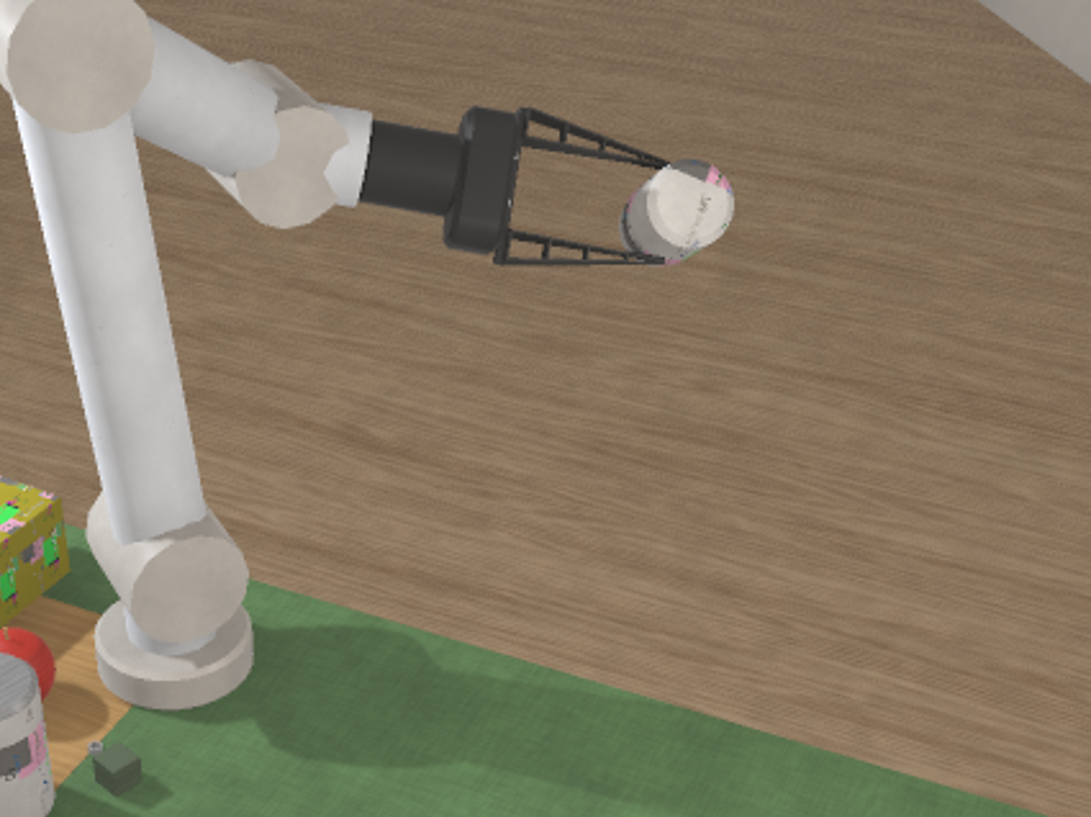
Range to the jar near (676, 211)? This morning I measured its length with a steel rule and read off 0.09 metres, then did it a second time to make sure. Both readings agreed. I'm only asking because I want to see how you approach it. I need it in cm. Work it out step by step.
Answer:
Real size ≈ 9.0 cm (from the question)
Endpoints: (630, 251), (723, 177)
Size in pixels = √((723 − 630)² + (251 − 177)²) = 119 px
Focal length ≈ 1900 px
Depth = focal length × real size ÷ size in pixels = 1900 × 9.0 ÷ 119 = 143.7 cm
